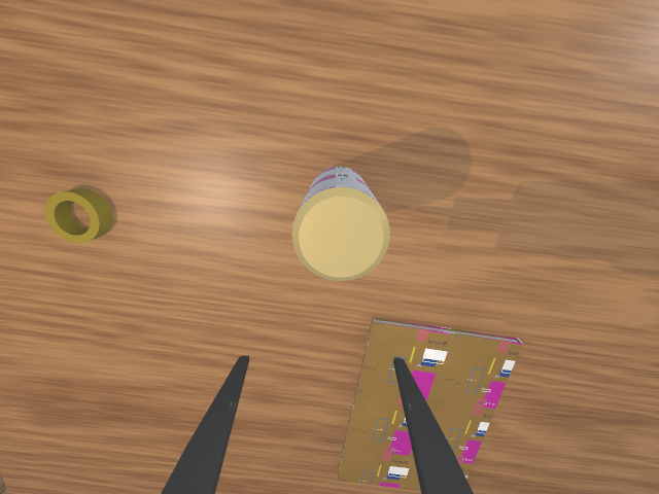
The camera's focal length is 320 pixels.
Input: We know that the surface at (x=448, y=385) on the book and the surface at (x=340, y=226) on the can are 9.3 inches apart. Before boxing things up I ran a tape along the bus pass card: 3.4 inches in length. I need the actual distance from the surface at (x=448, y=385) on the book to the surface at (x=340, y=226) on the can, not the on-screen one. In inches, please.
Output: 9.3
